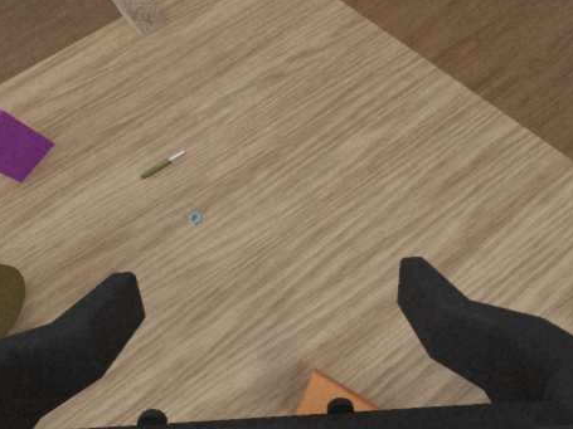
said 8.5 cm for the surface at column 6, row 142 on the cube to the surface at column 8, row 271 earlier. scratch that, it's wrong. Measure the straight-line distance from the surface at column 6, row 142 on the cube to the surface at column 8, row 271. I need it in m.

Around 0.133m.

